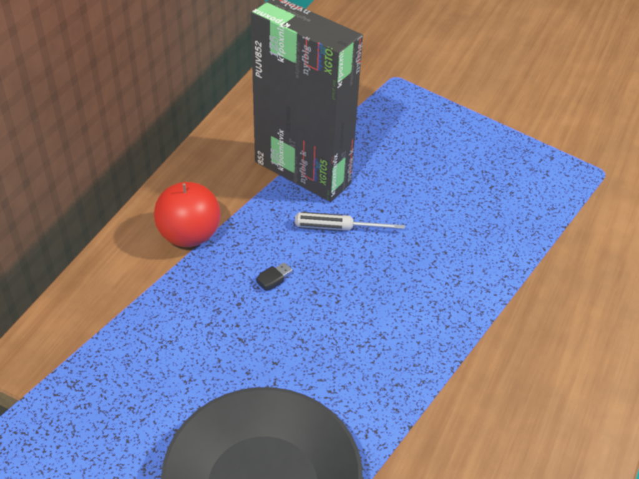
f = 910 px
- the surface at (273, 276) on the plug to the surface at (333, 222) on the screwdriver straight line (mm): 86
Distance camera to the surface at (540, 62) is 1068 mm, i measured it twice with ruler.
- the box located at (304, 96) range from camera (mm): 823
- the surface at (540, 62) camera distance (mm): 1068
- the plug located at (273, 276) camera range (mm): 814
